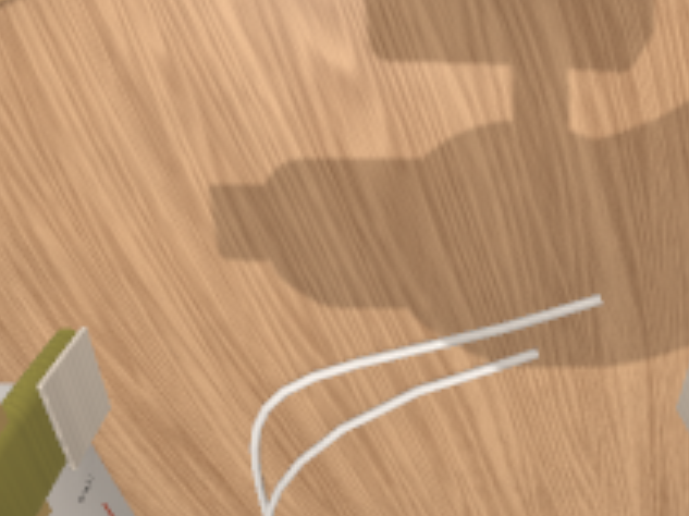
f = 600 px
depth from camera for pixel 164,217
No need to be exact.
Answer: 19 centimetres
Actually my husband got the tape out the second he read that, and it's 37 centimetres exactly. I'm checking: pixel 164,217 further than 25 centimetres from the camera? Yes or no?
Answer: Yes
